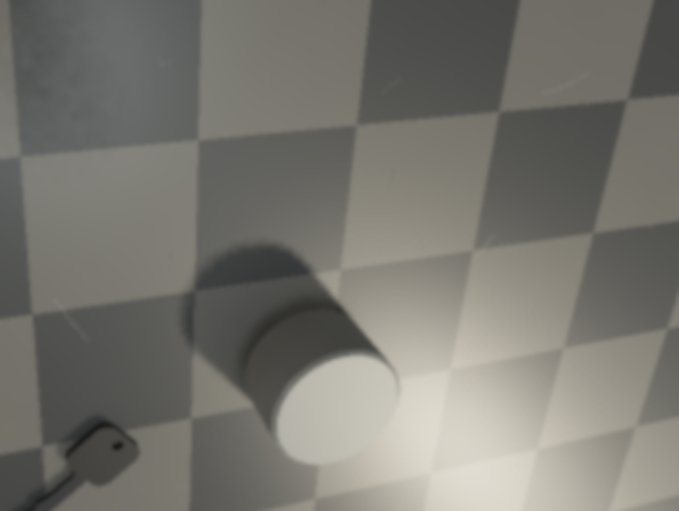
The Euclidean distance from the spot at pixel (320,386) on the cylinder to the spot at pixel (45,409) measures 9 cm.
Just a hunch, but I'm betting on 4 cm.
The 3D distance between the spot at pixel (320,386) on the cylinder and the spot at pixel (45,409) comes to 9 cm.
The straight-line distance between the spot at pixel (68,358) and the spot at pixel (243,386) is 6 cm.
